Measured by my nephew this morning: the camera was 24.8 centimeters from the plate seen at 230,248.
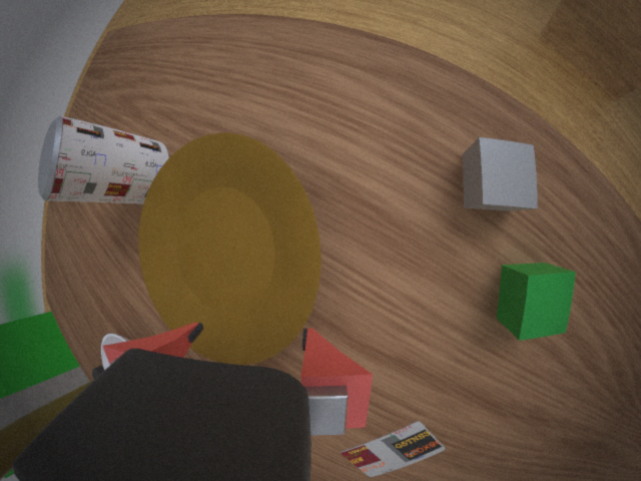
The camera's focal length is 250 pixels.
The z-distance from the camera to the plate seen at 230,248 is 24.8 centimeters.
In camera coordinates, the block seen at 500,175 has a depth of 14 centimeters.
